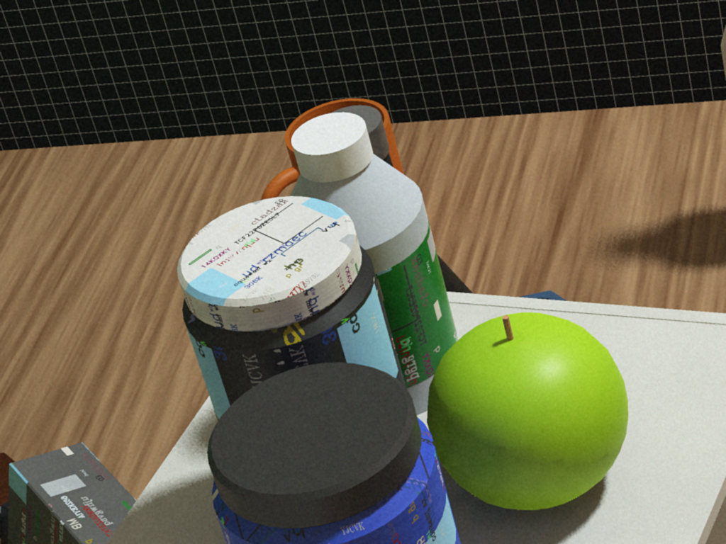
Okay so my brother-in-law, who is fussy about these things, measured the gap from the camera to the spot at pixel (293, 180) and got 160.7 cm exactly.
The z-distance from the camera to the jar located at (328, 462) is 81.6 cm.
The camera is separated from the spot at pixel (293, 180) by 160.7 cm.
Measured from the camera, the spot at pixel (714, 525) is 111.8 cm away.
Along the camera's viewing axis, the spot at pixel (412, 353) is 101.2 cm out.
